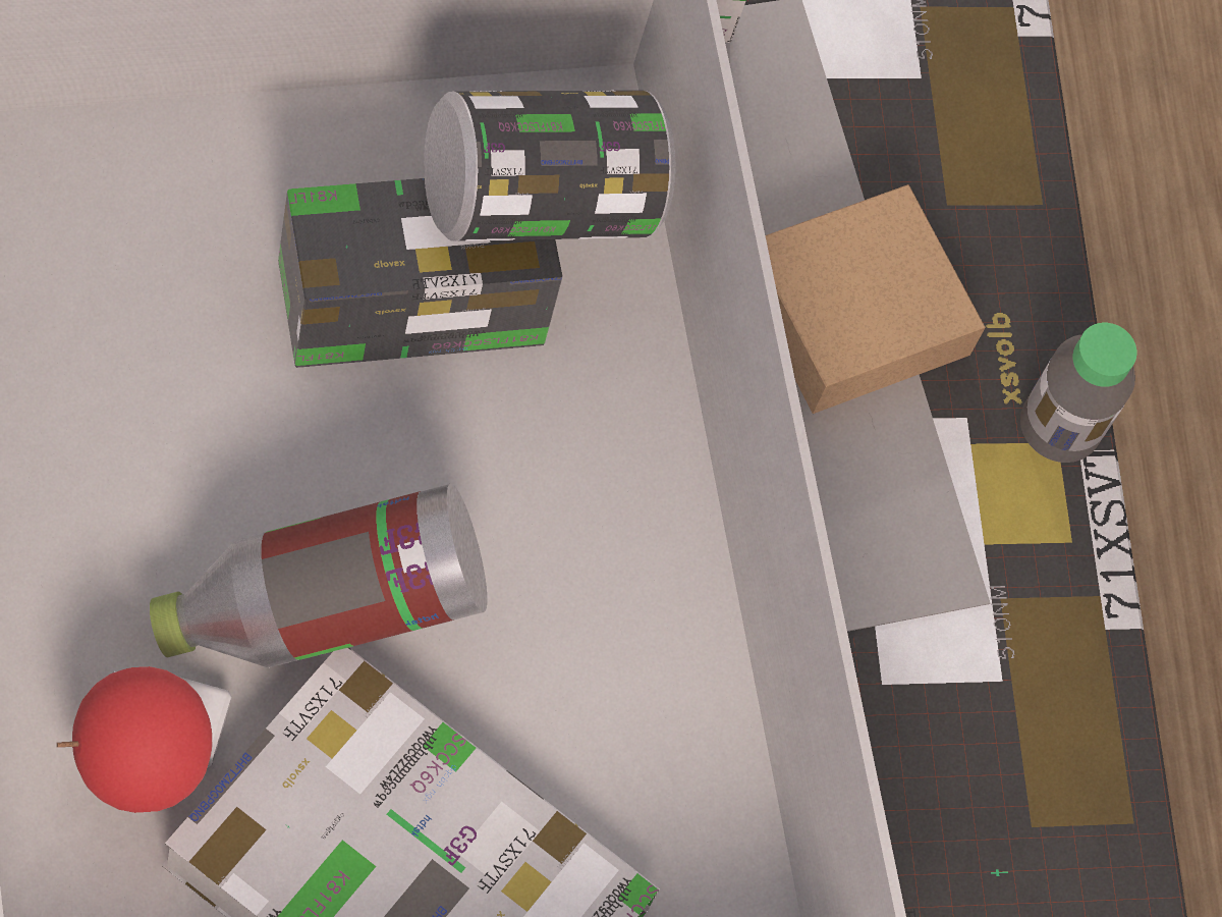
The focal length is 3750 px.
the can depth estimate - 1.84 m
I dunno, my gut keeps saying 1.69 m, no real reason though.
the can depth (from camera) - 1.84 m
